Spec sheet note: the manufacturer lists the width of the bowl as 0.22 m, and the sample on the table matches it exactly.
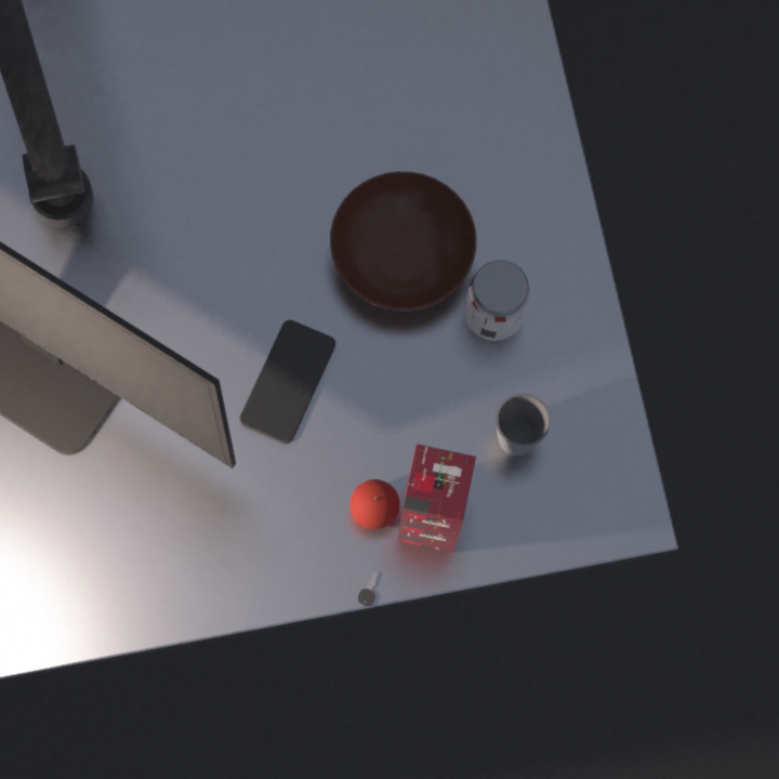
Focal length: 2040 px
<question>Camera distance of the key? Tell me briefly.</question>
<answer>The key is at a depth of 3.05 m.</answer>
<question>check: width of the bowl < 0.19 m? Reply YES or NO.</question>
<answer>NO</answer>
